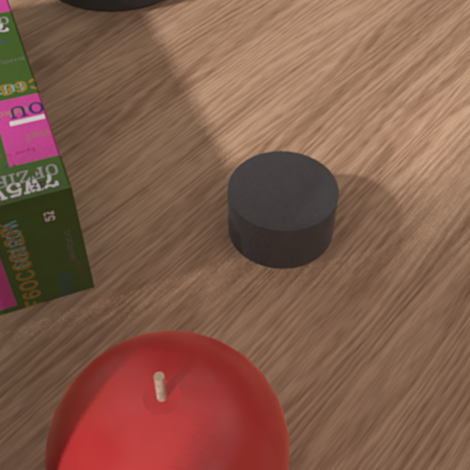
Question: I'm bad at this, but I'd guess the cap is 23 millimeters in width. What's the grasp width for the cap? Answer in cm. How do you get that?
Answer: Distance from the camera ≈ 29.0 cm
Endpoints: (227, 210), (336, 210)
Apparent size = 336 − 227 = 109 px
Focal length ≈ 750 px
Physical size = distance from the camera × apparent size / focal length = 29.0 × 109 / 750 = 4.2 cm
